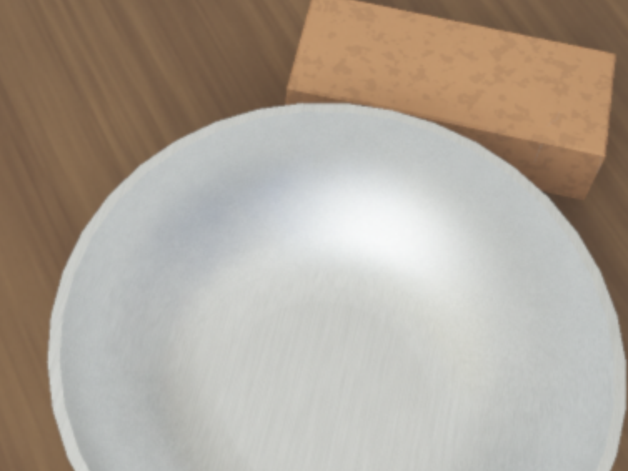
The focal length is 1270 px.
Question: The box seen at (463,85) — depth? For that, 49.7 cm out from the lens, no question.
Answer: 49.7 cm

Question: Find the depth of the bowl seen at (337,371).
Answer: About 46.6 cm

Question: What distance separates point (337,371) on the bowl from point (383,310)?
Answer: About 3.1 cm

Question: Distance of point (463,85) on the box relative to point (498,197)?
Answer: About 5.7 cm

